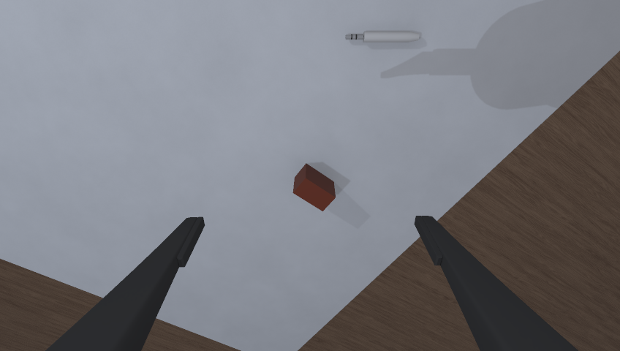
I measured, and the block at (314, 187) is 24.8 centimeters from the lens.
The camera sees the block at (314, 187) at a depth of 24.8 centimeters.
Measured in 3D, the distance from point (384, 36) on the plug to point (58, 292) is 165.7 centimeters.
